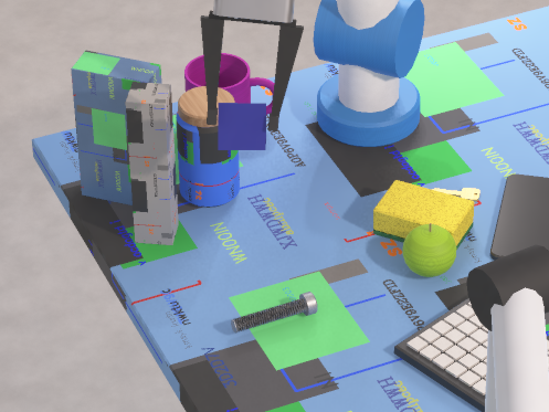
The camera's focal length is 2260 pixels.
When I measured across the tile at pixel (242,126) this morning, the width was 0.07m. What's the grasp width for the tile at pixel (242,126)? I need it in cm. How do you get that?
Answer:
True size ≈ 7.0 cm (as stated)
There's nothing to calculate: the width is 7.0 cm.
